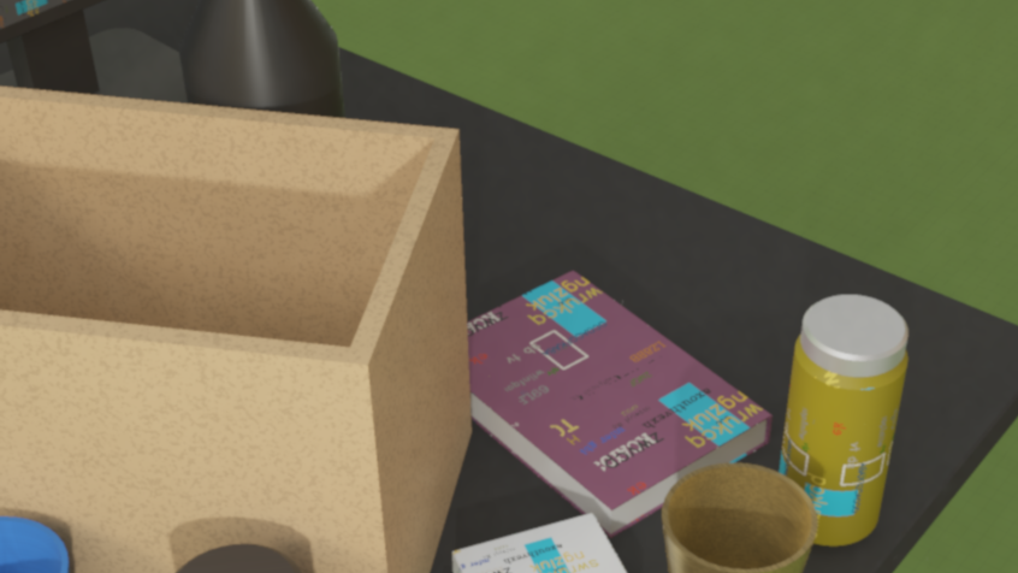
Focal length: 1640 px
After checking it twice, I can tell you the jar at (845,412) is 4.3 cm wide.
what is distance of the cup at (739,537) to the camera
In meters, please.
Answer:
approx. 0.65 m
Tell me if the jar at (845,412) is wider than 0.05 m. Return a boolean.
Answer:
false
